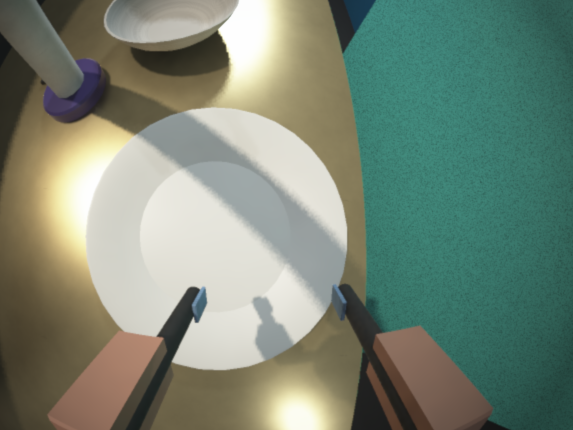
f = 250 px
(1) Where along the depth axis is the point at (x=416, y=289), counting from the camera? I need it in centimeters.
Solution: Roughly 60.6 cm.
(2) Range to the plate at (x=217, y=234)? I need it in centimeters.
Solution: It's 22.7 cm away.
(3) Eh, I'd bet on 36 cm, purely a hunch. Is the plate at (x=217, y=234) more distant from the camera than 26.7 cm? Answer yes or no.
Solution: No.
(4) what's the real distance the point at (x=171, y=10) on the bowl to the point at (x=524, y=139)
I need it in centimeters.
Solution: roughly 63.1 cm
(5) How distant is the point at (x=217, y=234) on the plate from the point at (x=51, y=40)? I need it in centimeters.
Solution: Straight line: 26.1 cm.
